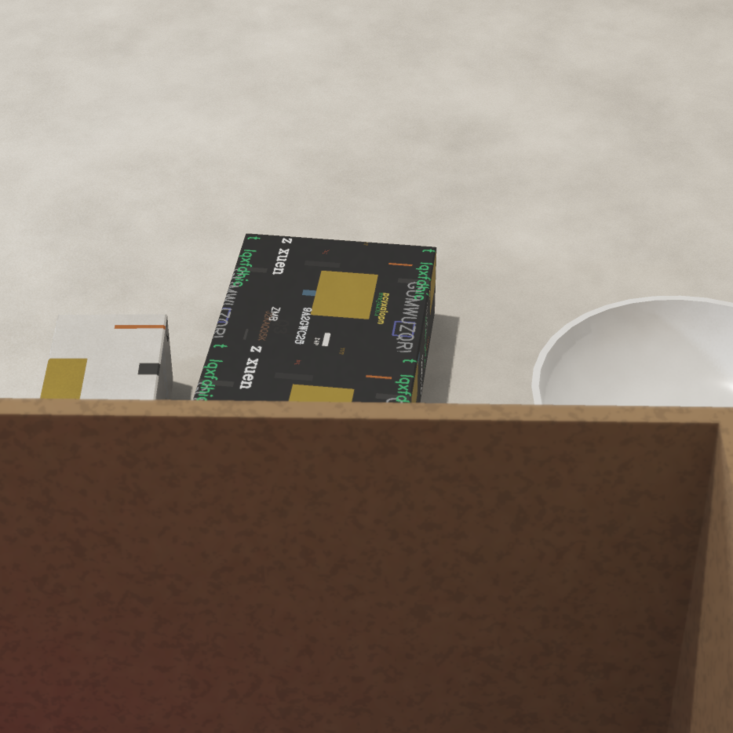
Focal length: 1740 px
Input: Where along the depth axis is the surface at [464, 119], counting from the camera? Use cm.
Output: Around 94.1 cm.
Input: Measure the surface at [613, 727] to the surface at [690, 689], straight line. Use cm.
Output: About 4.2 cm apart.
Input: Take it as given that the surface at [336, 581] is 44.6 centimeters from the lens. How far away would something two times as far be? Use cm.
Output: That comes to 89.2 cm.
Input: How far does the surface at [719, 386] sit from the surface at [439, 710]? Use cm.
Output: It comes to 32 cm.
